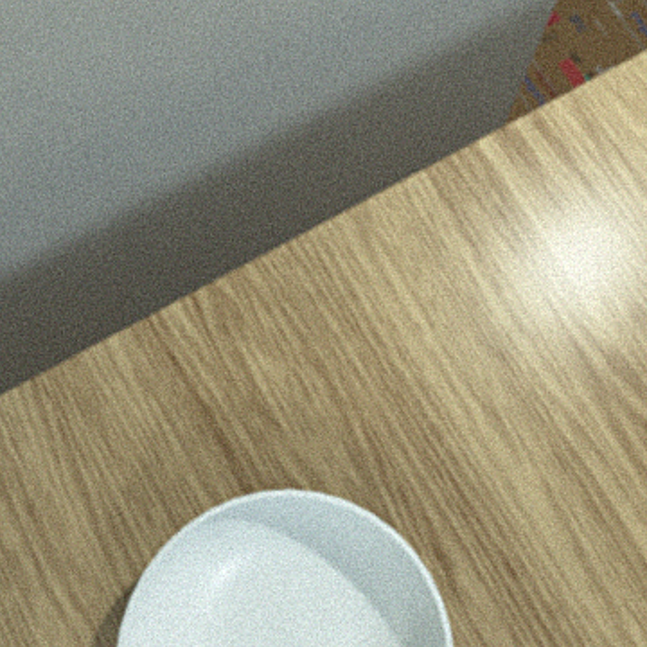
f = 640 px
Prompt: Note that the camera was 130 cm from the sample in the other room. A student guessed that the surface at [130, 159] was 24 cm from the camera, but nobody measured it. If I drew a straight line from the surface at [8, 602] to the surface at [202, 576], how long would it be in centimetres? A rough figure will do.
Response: 12

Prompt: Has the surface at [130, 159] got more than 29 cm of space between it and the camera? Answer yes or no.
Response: Yes.

